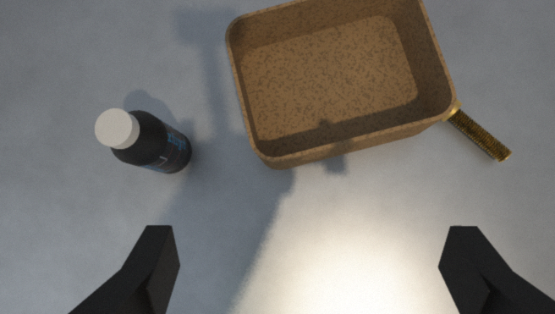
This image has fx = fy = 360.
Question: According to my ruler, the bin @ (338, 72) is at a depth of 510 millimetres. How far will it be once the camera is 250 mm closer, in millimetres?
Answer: 260 mm.

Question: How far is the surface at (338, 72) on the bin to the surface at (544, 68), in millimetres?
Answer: About 279 mm.

